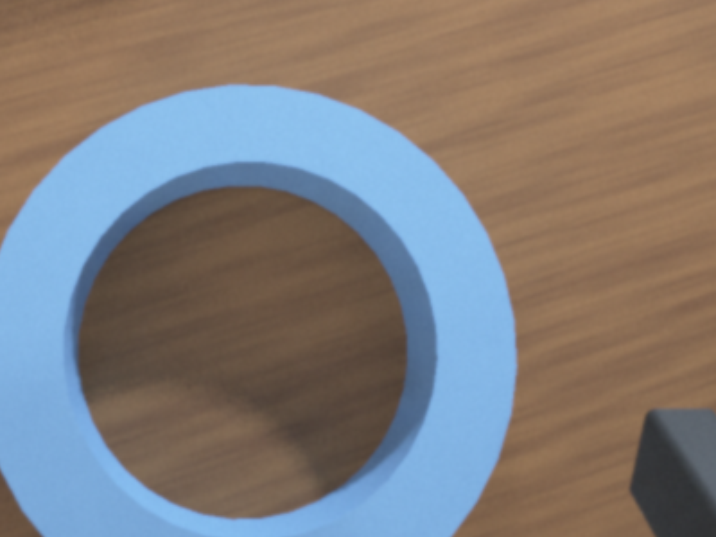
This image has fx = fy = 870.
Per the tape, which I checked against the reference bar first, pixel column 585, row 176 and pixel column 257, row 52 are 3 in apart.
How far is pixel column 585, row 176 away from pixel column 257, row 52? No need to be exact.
The distance from pixel column 585, row 176 to pixel column 257, row 52 is 3 in.
